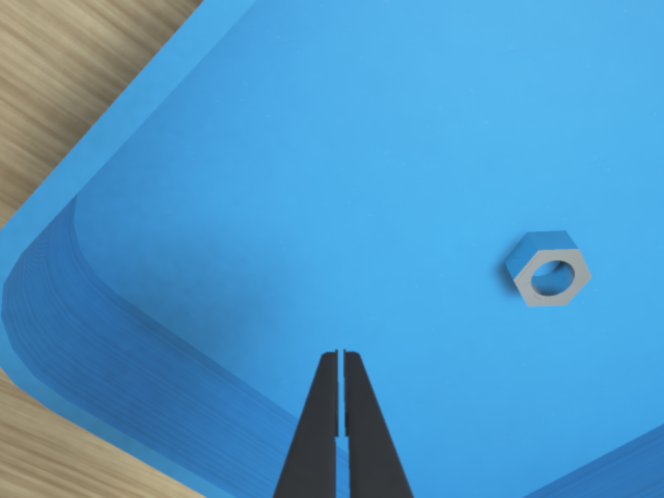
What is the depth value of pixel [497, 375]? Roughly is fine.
26 cm
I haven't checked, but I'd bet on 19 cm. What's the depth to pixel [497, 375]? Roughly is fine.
26 cm
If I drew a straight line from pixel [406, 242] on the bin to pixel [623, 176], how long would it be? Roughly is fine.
8 cm
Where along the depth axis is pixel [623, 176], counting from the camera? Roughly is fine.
20 cm
